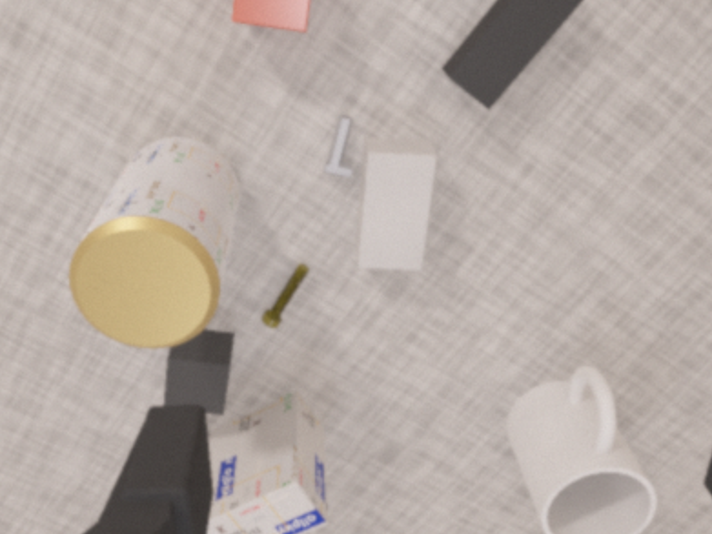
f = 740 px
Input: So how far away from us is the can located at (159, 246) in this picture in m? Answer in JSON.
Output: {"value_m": 0.308}
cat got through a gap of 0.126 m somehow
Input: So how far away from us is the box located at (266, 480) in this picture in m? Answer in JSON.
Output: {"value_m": 0.431}
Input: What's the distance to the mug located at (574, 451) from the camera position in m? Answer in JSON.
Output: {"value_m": 0.447}
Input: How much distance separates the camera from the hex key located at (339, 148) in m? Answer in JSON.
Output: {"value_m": 0.413}
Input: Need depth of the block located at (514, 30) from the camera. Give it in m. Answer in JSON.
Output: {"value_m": 0.376}
